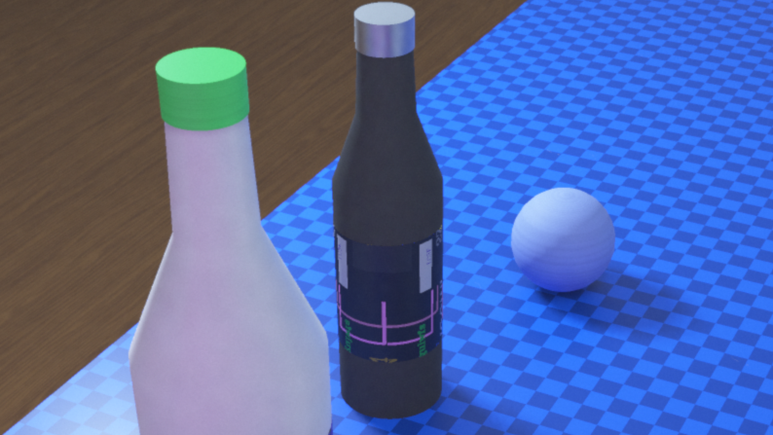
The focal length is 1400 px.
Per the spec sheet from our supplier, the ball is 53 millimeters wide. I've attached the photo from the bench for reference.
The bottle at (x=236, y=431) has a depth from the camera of 417 millimeters.
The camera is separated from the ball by 708 millimeters.
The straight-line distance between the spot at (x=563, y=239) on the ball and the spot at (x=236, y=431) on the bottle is 329 millimeters.
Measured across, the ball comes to 53 millimeters.
